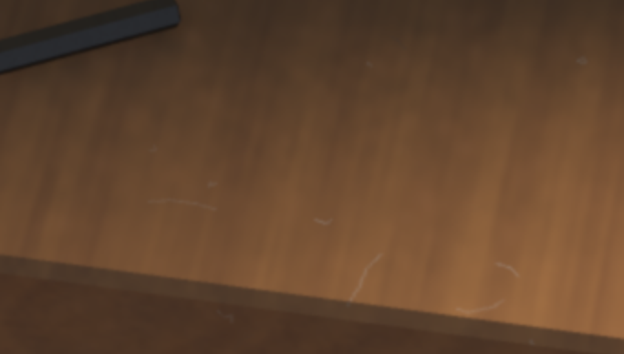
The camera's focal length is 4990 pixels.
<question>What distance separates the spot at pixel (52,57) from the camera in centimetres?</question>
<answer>78.8</answer>
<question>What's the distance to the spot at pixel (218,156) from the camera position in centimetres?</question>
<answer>77.6</answer>
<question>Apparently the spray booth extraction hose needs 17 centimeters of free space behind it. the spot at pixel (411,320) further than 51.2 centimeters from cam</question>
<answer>yes</answer>
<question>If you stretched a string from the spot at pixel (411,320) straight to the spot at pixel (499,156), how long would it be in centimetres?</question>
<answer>3.7</answer>
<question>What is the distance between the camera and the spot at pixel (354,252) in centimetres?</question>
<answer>76.2</answer>
